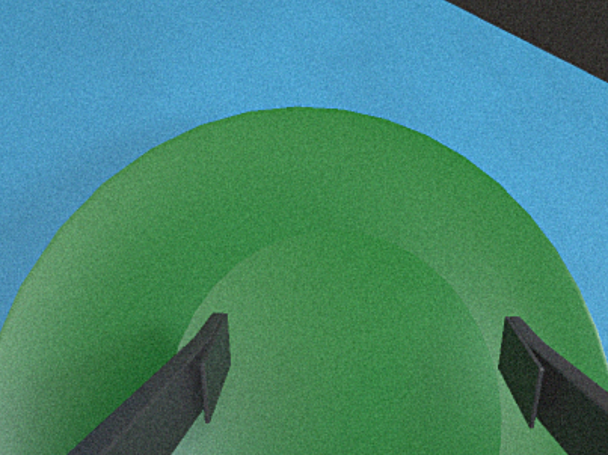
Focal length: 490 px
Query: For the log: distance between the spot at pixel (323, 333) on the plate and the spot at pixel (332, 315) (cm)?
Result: 0.9 cm
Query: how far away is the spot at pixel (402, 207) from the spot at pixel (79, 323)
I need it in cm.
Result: 14 cm
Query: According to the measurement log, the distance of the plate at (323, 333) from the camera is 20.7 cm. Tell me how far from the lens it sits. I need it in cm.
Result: 20.7 cm
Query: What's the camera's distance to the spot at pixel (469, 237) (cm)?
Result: 23.8 cm
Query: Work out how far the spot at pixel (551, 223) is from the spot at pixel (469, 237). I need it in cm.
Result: 6.9 cm
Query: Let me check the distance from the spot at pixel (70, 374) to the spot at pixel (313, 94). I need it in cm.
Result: 16.6 cm
